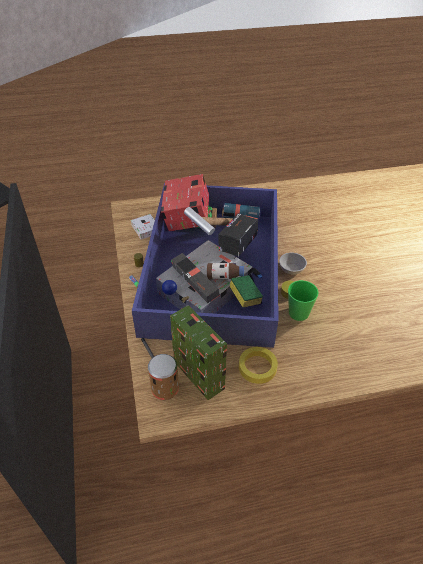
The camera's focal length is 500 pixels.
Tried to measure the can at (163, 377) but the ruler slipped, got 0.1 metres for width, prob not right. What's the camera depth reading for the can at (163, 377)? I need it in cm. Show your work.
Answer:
Actual size ≈ 7.0 cm
Opposite edges: (149, 378), (177, 375)
Size in pixels = √((177 - 149)² + (378 - 375)²) = 28 px
Depth = focal length × actual size / size in pixels = 500 × 7.0 / 28 = 125.0 cm
